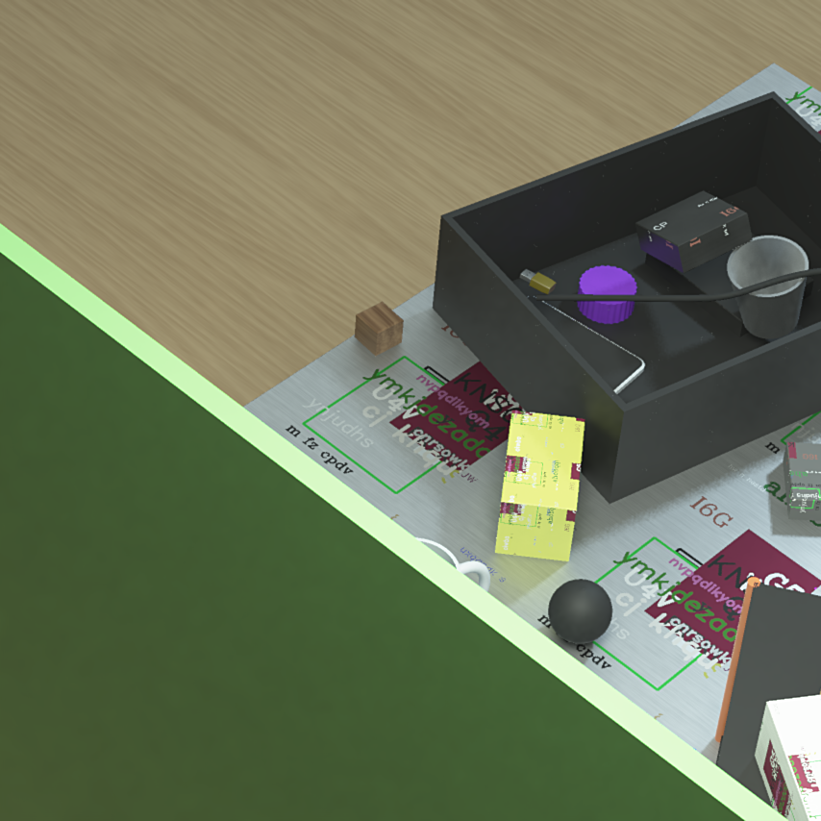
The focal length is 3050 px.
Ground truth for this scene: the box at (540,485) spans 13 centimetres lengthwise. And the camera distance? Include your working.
Real span ≈ 13.0 cm (as stated)
Edge pixels: (532, 557), (549, 415)
Span in the image = √((549 − 532)² + (557 − 415)²) = 143 px
Distance from the camera = focal length × real span ÷ span in the image = 3050 × 13.0 ÷ 143 = 277.3 cm
